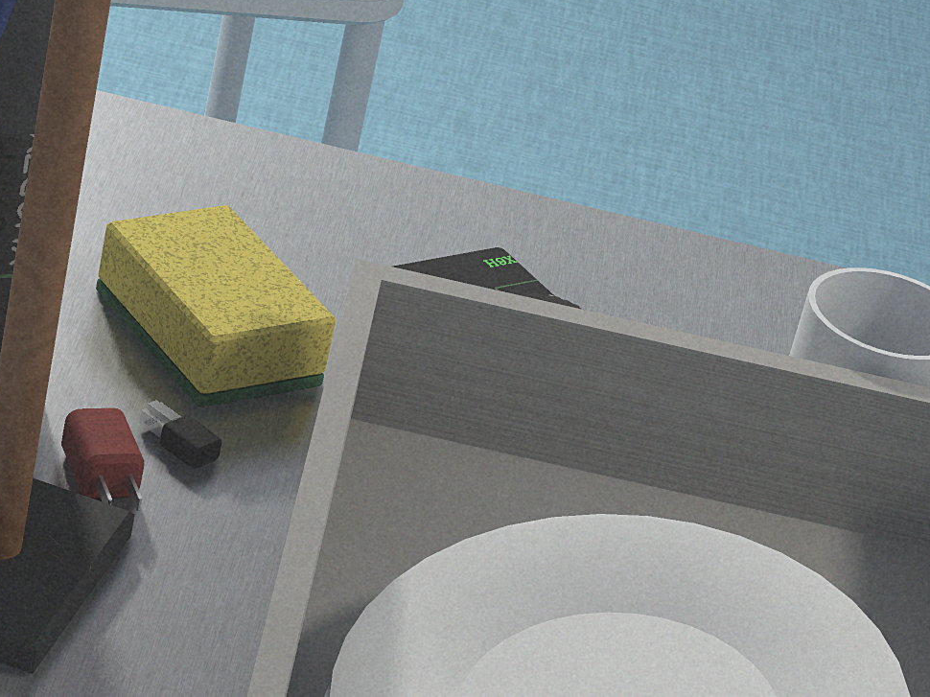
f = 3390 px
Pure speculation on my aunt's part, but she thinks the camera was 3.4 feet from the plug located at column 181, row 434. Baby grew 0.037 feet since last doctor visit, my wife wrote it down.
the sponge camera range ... 4.8 feet.
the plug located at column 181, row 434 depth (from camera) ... 4.7 feet.
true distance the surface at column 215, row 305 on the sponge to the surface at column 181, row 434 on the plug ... 0.2 feet.
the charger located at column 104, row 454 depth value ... 4.5 feet.
